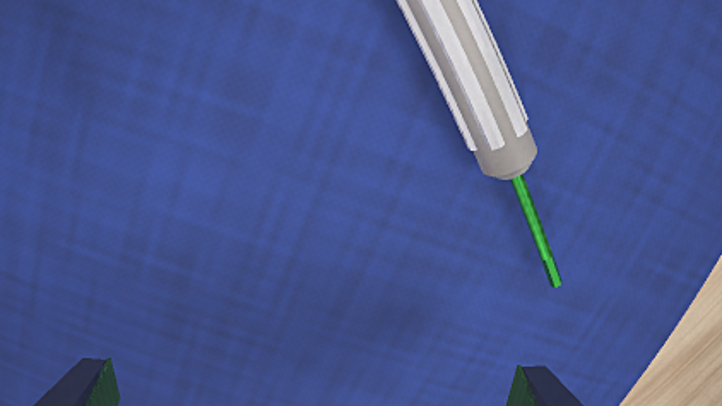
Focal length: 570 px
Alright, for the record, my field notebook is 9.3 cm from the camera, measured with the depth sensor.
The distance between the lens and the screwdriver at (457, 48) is 11 cm.
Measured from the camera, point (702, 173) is 15 cm away.
